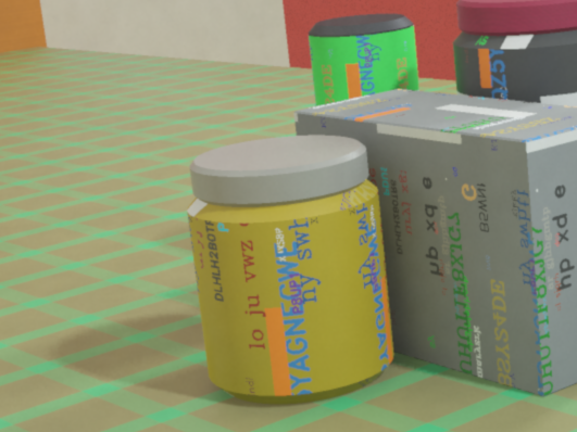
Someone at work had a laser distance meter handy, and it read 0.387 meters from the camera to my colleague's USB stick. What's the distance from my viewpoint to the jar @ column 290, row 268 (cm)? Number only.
61.8
